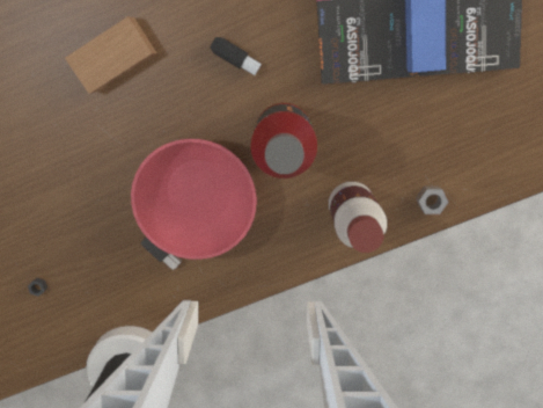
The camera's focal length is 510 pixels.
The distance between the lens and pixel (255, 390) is 1.6 m.
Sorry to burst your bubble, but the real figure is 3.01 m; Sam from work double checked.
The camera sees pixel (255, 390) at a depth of 3.01 m.
